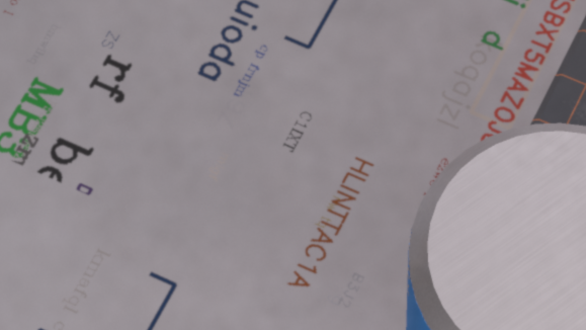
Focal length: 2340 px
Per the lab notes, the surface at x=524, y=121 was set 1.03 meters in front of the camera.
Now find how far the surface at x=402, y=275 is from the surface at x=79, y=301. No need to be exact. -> 0.14 meters
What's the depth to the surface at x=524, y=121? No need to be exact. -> 1.03 meters
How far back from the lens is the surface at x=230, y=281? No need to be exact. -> 1 meter
